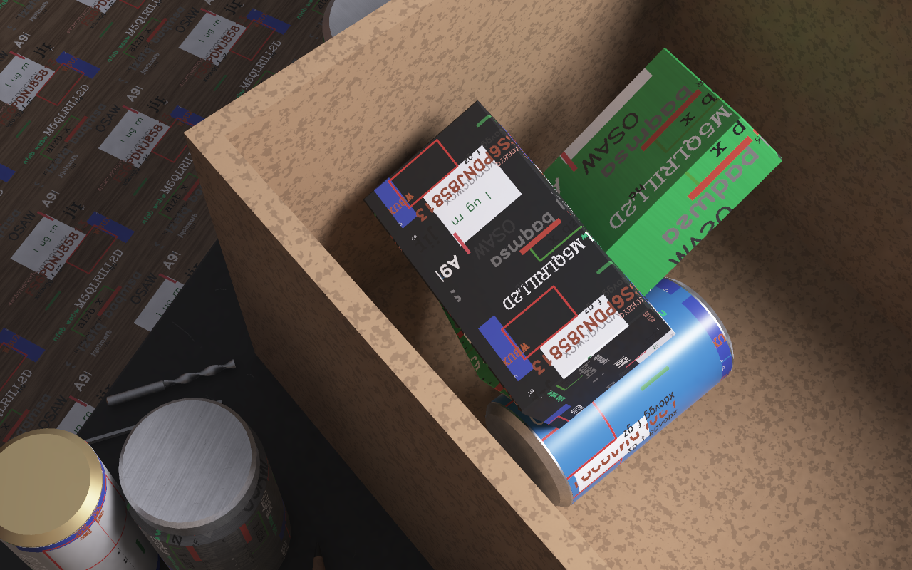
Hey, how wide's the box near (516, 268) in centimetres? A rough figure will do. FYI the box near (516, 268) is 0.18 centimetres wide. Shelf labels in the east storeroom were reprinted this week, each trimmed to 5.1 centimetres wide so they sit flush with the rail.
That 0.18 centimetres doesn't fit this picture. I'd estimate 7 centimetres.
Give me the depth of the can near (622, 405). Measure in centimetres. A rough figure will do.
approximately 64 centimetres
